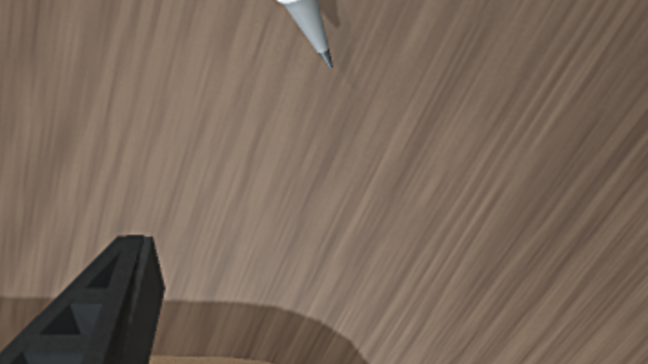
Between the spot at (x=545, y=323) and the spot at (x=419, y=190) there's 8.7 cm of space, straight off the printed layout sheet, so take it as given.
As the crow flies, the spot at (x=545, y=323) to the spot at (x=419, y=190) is 8.7 cm.
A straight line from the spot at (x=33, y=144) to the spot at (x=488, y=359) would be 19 cm long.
